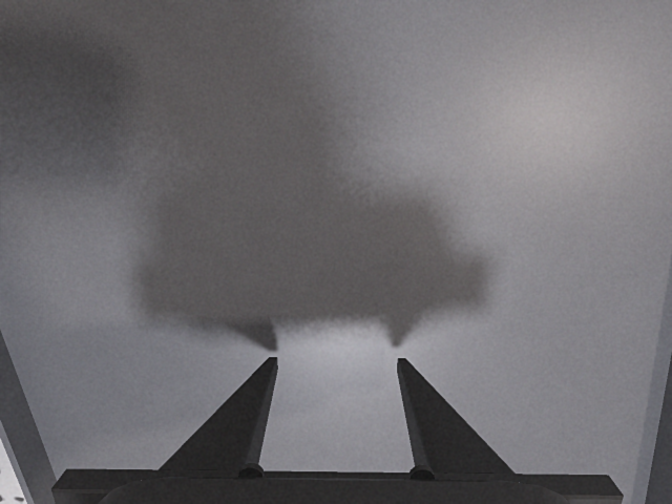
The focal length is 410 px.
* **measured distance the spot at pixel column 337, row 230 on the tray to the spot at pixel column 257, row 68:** 55 mm.
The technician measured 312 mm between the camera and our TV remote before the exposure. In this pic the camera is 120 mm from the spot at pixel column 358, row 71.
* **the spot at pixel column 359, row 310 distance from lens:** 143 mm.
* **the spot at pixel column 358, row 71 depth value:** 120 mm.
